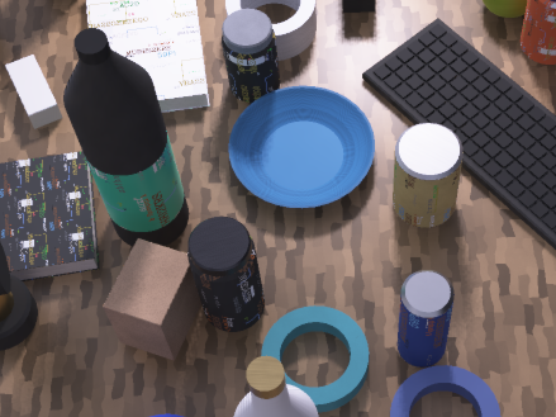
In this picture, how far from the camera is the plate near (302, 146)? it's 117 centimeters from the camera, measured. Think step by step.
Depth ≈ 117.0 cm, as given
No estimate is needed, so the answer is 117.0 cm.
